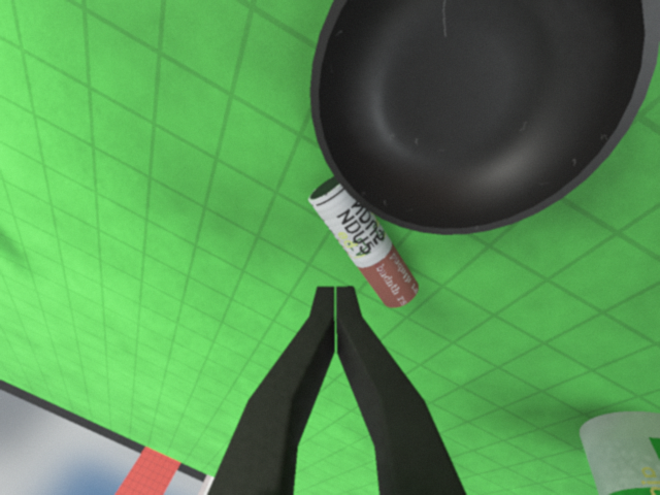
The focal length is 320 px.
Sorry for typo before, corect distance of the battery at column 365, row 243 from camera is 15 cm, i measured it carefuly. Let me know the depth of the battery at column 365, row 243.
15 cm
